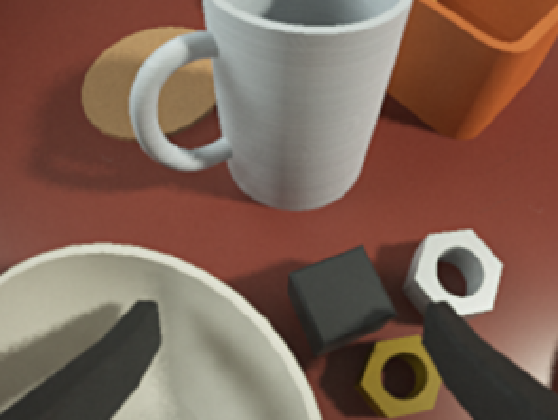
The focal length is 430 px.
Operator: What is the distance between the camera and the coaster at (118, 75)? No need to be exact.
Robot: Close to 25 cm.
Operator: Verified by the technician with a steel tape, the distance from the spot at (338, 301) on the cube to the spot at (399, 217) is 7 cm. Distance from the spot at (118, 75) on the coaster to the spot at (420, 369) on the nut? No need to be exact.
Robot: It comes to 23 cm.
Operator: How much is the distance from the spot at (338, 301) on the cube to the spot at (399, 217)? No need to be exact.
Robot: I get 7 cm.
